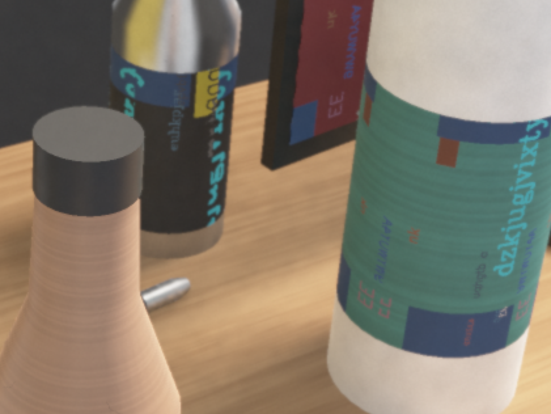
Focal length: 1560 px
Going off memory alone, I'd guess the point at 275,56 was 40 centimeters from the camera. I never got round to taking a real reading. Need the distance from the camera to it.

67.3 centimeters.

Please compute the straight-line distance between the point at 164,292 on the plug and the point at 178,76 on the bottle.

10.3 centimeters.

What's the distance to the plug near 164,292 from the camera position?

74.2 centimeters.

